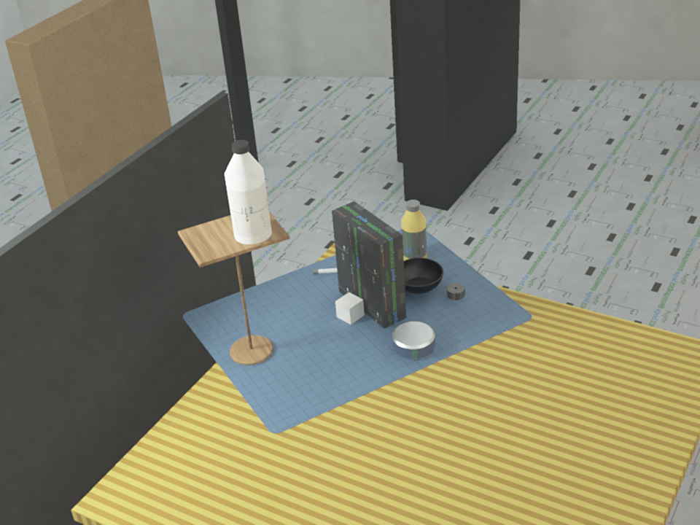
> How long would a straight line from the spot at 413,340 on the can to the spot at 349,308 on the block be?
17 cm
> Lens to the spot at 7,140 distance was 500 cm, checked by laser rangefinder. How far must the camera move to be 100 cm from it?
400 cm
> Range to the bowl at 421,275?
226 cm
